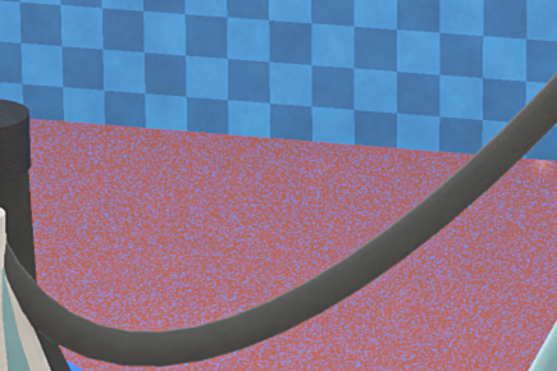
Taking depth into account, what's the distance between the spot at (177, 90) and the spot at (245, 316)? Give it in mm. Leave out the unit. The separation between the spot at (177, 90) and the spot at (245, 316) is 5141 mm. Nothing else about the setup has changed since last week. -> 5141
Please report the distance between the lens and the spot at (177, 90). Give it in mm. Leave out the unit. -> 6506
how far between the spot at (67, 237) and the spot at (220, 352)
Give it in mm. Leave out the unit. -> 4710
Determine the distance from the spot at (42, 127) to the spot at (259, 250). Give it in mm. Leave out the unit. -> 671
